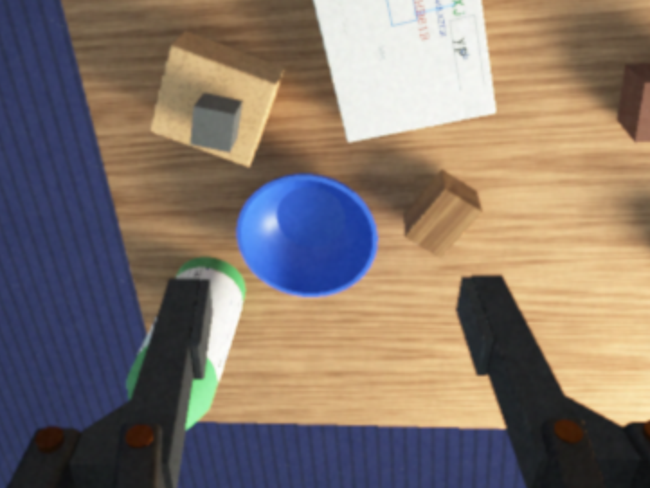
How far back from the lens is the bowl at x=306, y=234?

The bowl at x=306, y=234 is at a depth of 47 centimeters.

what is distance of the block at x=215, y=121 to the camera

The range from the camera to the block at x=215, y=121 is 37 centimeters.

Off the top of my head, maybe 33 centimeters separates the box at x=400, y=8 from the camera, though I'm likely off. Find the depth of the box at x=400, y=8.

Relative to the camera, the box at x=400, y=8 sits at a depth of 36 centimeters.

